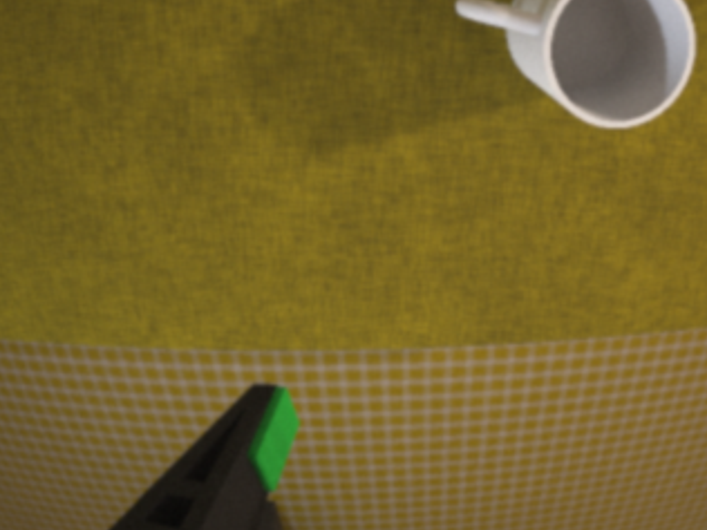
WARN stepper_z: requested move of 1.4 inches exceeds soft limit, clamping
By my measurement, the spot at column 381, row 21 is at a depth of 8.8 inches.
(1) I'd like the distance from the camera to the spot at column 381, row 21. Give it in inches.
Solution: 8.8 inches
